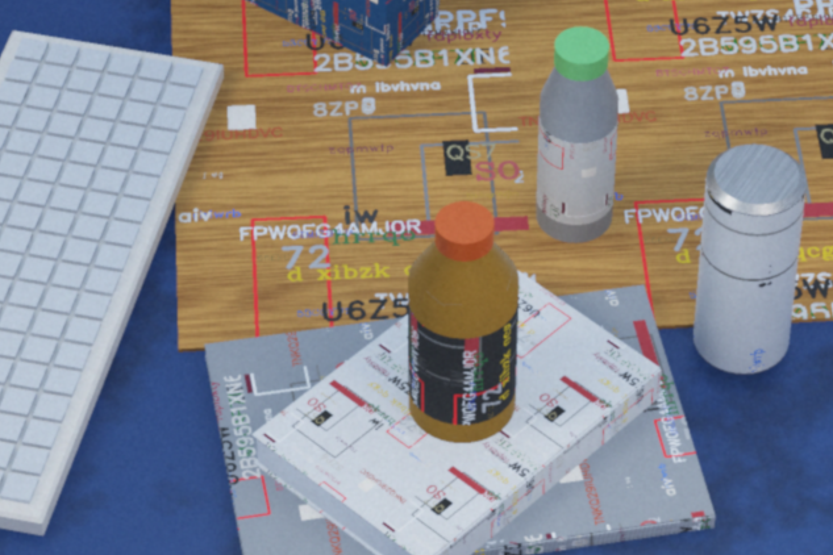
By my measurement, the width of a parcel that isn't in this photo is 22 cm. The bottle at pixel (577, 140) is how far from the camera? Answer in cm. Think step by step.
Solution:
Real size ≈ 4.3 cm
Edges: (538, 133), (616, 136)
Apparent size = √((616 - 538)² + (136 - 133)²) = 78 px
Focal length ≈ 3570 px
Distance = focal length × real size / apparent size = 3570 × 4.3 / 78 = 196.8 cm
